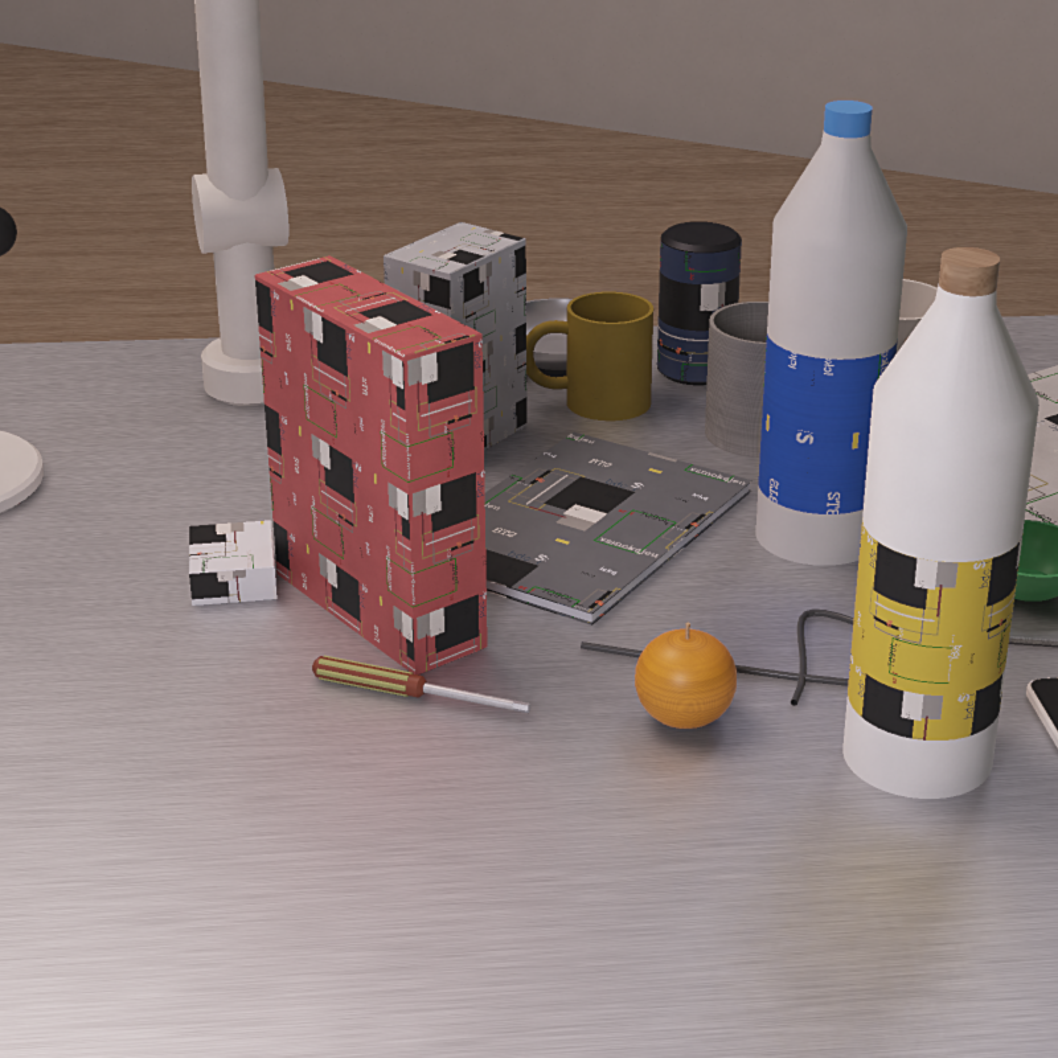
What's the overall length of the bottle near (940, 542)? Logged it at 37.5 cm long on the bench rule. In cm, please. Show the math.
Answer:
Actual size = 37.5 cm (from the question)
There's nothing to calculate: the length is 37.5 cm.
